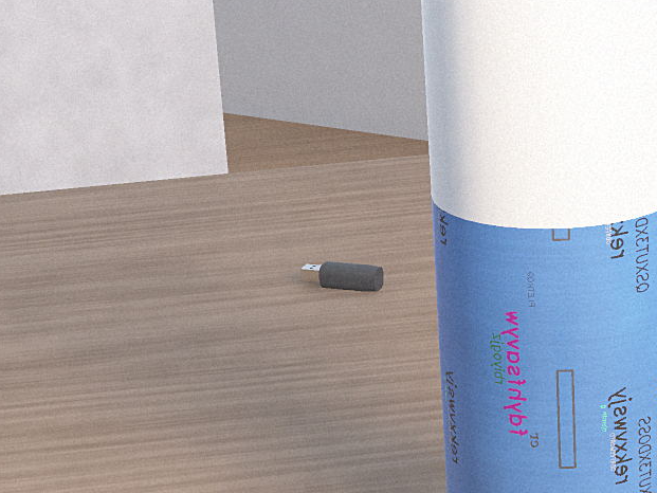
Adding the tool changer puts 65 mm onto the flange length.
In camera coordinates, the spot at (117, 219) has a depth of 1213 mm.
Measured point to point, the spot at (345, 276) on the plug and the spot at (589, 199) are 416 mm apart.
